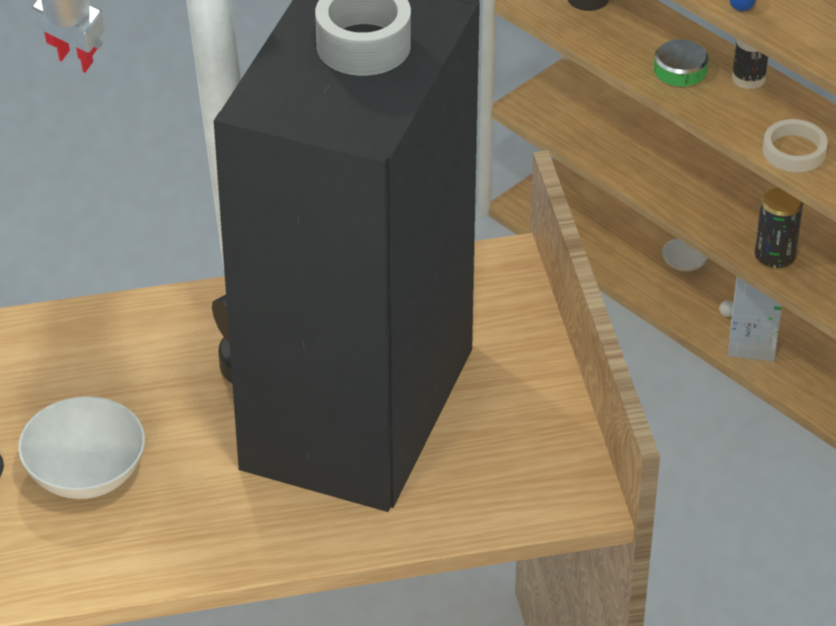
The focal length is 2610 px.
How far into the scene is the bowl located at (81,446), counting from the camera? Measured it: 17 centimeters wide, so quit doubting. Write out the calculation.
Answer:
True span = 17.0 cm (from the question)
Opposite edges: (18, 447), (142, 447)
Span in the image = 142 - 18 = 124 px
Distance = focal length · true span / span in the image = 2610 · 17.0 / 124 = 357.8 cm
